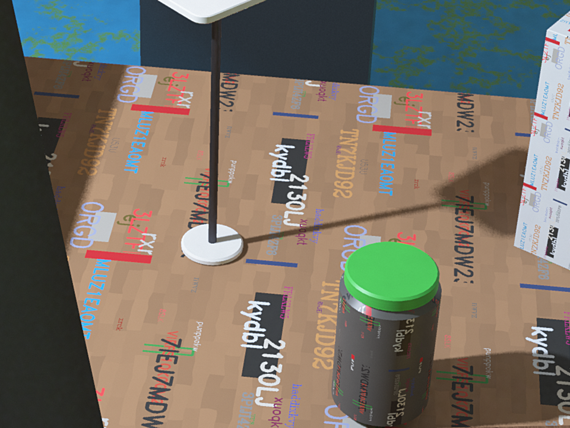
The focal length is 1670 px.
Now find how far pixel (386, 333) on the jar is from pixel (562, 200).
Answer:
31.9 centimeters
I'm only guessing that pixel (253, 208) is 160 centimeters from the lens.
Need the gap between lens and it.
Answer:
174.8 centimeters
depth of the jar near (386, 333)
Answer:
141.7 centimeters
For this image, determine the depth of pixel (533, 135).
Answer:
163.1 centimeters
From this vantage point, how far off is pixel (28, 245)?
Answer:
90.8 centimeters
